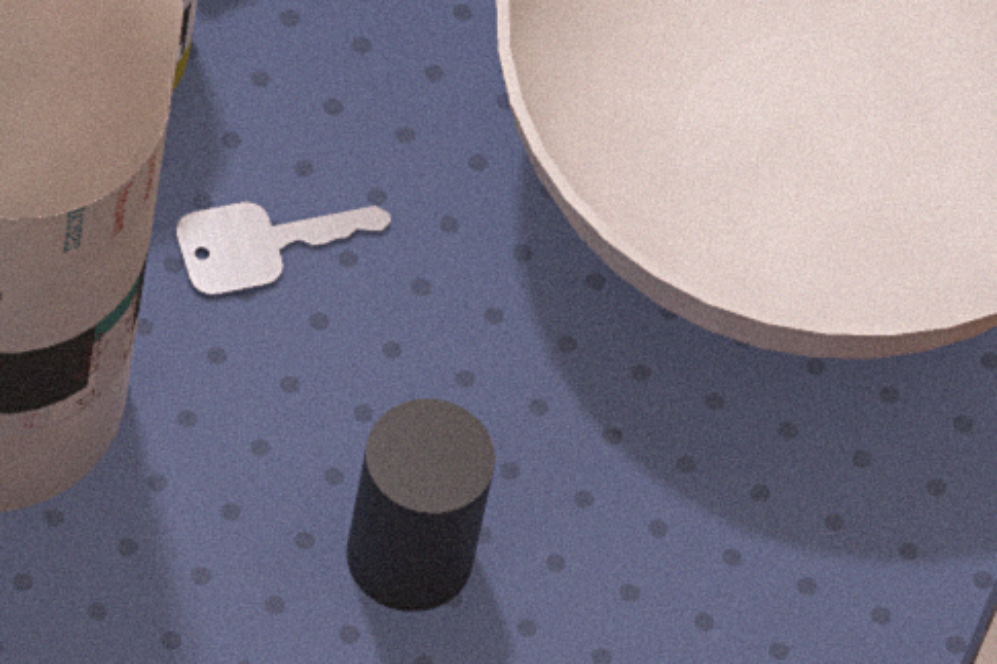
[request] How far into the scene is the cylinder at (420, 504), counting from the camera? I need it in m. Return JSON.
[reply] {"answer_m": 2.54}
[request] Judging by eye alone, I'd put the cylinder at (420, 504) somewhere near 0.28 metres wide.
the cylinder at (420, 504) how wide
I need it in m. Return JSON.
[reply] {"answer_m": 0.03}
